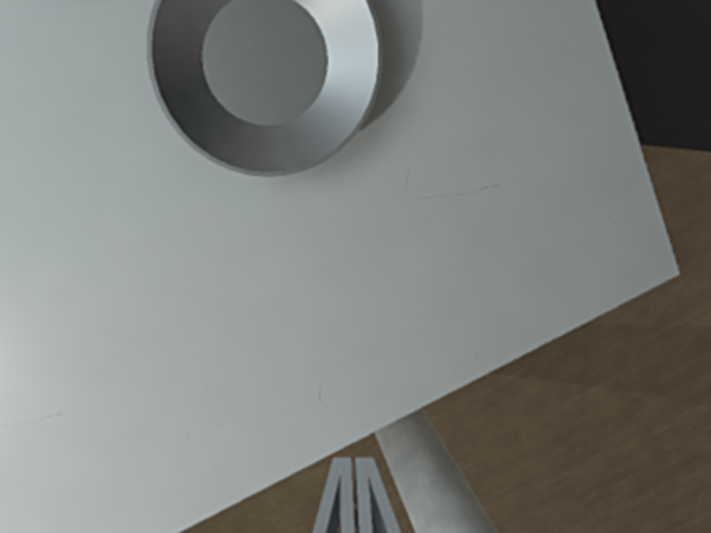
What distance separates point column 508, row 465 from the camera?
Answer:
Close to 1534 mm.
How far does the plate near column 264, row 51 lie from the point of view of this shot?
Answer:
Roughly 397 mm from the viewpoint.
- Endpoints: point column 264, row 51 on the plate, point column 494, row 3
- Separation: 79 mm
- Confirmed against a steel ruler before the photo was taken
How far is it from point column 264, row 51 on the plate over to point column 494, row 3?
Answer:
It comes to 79 mm.
